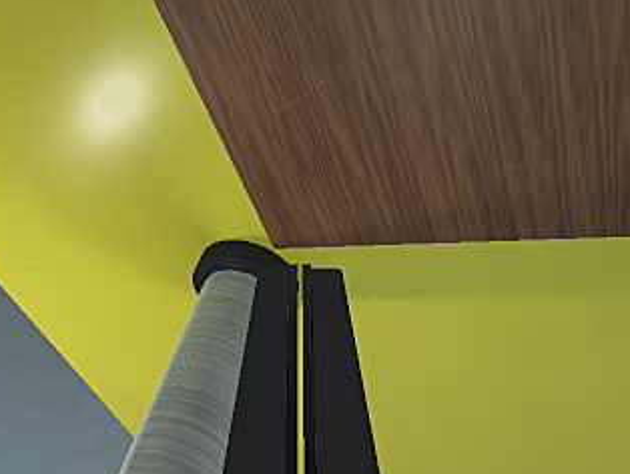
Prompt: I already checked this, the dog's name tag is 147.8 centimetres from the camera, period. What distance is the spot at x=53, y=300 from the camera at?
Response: 68.3 centimetres.

